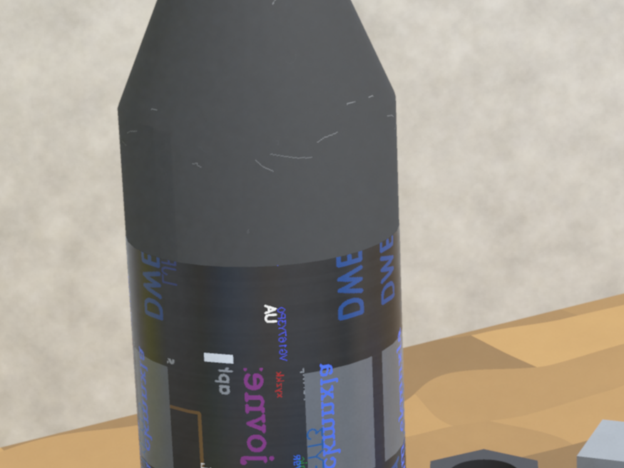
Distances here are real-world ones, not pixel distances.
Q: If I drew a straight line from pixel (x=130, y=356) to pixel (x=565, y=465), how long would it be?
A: About 2150 mm apart.
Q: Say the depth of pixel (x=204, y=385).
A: Maybe 545 mm.
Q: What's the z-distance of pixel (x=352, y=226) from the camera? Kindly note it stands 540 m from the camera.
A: Roughly 539 mm. The 540 m figure must have the wrong number or unit.
